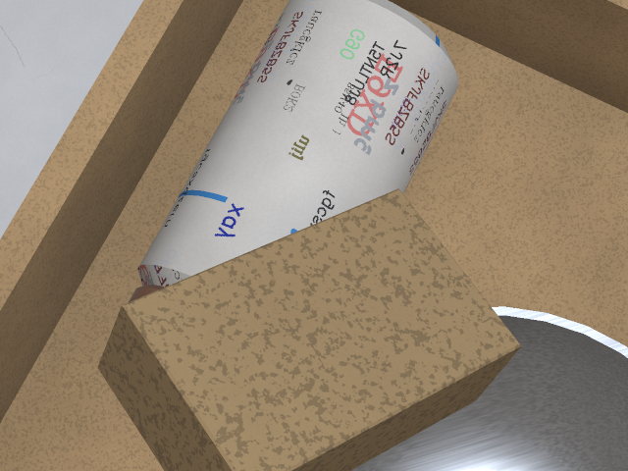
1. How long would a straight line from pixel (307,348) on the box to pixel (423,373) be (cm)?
3.5 centimetres
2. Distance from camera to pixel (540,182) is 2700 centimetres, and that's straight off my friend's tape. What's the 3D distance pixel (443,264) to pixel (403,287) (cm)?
1.8 centimetres
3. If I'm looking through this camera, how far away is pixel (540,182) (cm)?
2700 centimetres can't be right. It looks like about 53.6 centimetres.
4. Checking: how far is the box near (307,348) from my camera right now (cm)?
40.1 centimetres
